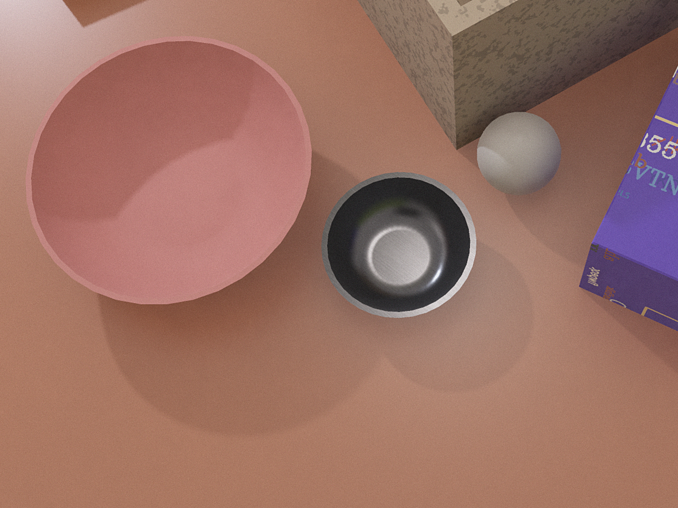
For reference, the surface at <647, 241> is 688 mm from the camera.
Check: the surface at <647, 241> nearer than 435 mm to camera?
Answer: no
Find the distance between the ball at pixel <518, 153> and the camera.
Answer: 756 mm
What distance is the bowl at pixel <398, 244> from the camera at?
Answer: 798 mm
